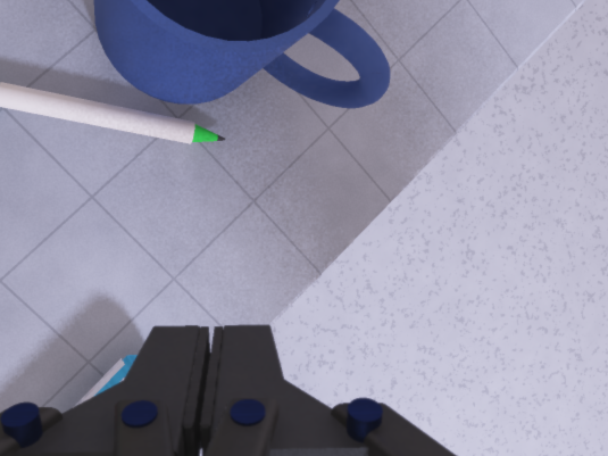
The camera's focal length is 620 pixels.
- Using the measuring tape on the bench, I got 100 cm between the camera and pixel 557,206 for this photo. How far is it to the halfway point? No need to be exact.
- 50 cm
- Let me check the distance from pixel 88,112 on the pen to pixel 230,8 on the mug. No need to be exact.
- 6 cm
